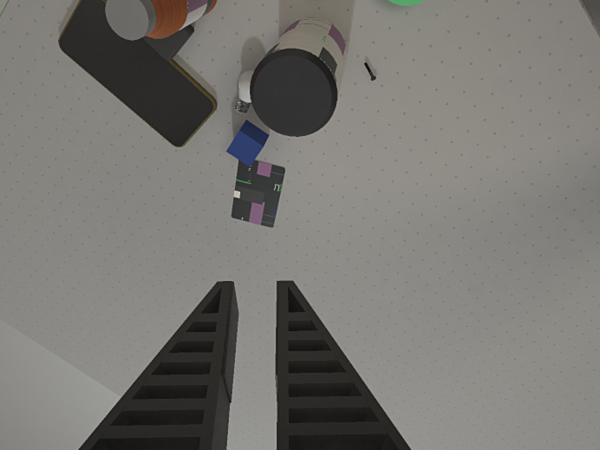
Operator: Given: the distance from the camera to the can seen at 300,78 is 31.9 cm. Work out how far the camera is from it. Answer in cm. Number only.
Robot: 31.9
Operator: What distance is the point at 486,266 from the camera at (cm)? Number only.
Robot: 53.7
